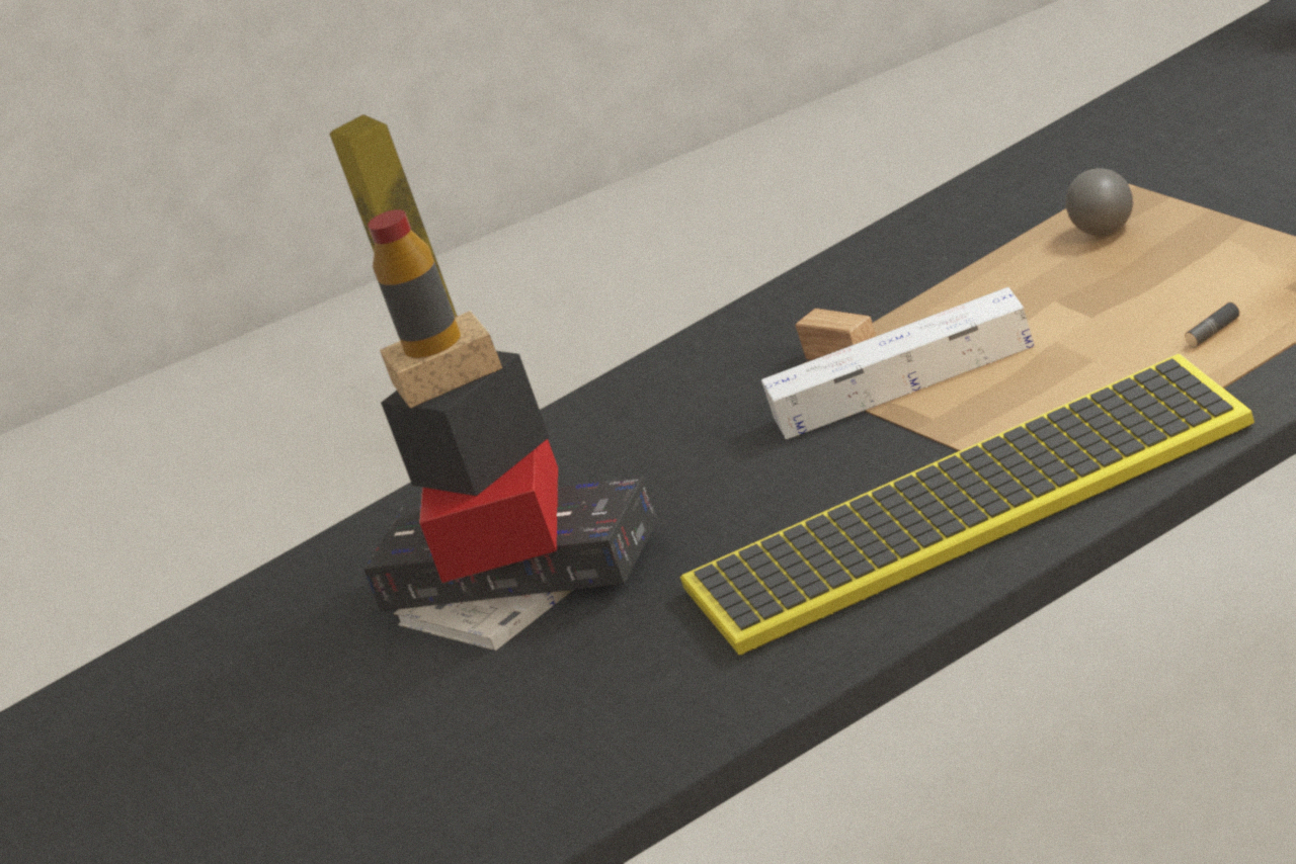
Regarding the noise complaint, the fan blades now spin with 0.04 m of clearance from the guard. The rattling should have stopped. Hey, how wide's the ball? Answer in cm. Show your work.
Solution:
Depth ≈ 359.5 cm
Edges: (1065, 201), (1132, 201)
Size in the image = 1132 - 1065 = 67 px
Focal length ≈ 4300 px
True size = depth × size in the image / focal length = 359.5 × 67 / 4300 = 5.6 cm
